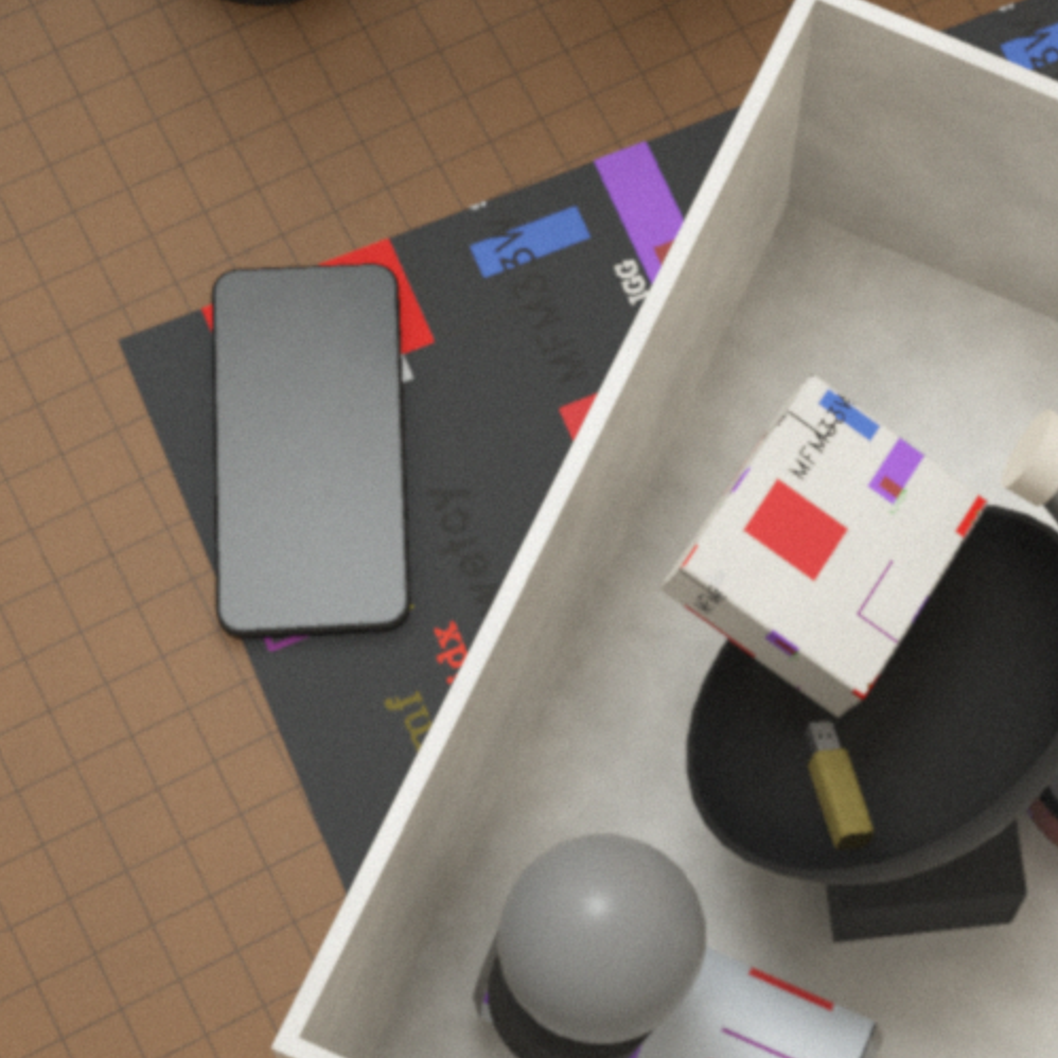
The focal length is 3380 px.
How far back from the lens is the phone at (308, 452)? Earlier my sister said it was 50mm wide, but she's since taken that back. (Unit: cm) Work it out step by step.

Physical span ≈ 6.9 cm
Opposite edges: (215, 454), (403, 447)
Span in the image = sqrt((403 - 215)^2 + (454 - 447)^2) = 188 px
Distance from the camera = focal length * physical span / span in the image = 3380 * 6.9 / 188 = 124.1 cm
